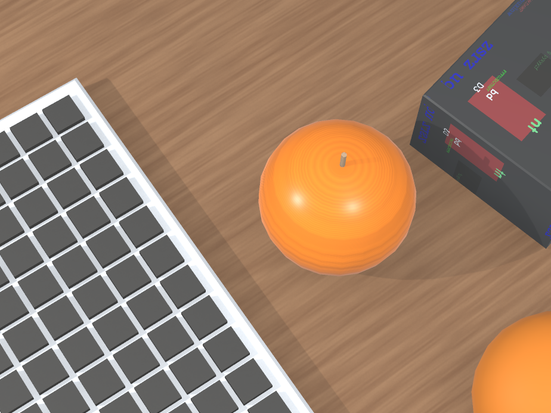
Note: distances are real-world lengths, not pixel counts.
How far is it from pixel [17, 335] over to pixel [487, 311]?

~228 millimeters

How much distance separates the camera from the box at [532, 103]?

~598 millimeters

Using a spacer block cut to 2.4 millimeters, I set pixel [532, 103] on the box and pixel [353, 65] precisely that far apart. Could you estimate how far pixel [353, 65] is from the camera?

~666 millimeters

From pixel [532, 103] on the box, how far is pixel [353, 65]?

2.4 millimeters can't be right. It looks like about 110 millimeters.

